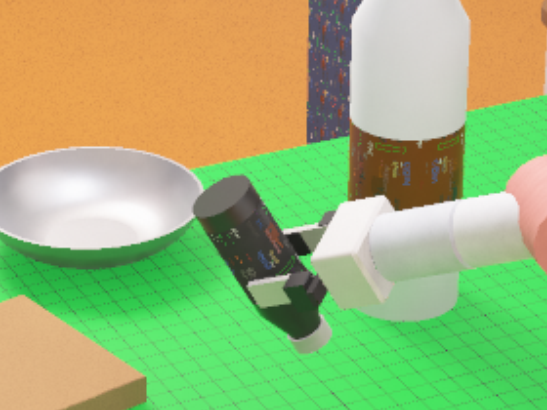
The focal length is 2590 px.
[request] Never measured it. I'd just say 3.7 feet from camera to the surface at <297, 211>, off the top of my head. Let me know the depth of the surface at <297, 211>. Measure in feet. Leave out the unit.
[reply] 7.1
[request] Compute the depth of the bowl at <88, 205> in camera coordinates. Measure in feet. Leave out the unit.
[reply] 7.1
